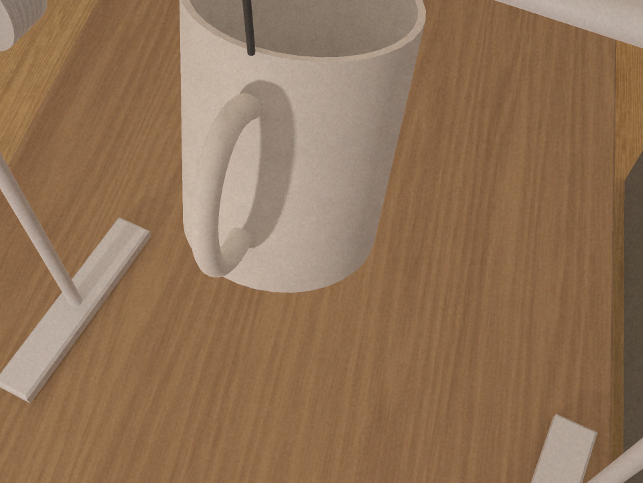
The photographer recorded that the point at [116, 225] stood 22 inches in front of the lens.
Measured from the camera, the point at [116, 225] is 22 inches away.
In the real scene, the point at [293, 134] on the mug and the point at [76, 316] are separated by 13 inches, point to point.
